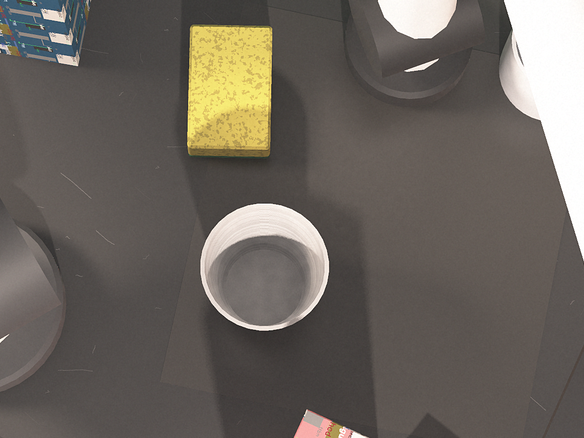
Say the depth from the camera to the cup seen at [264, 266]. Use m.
Approximately 1.7 metres.
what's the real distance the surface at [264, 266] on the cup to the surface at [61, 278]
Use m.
Approximately 0.15 metres.
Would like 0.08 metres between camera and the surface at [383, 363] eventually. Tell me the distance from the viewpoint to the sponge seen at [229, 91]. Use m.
Approximately 1.7 metres.
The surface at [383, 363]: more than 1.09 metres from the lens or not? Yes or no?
yes
